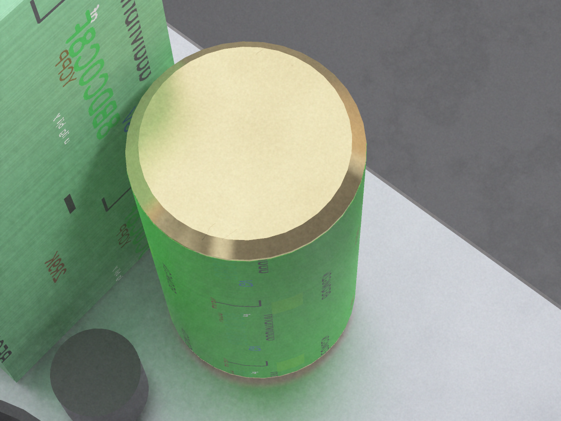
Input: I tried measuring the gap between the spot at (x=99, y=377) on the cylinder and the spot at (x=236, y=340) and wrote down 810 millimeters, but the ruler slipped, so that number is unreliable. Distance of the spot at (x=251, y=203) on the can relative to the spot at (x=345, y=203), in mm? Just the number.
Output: 25
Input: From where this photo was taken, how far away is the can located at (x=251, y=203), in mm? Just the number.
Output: 363
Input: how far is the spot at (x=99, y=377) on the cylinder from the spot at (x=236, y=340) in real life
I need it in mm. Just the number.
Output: 52
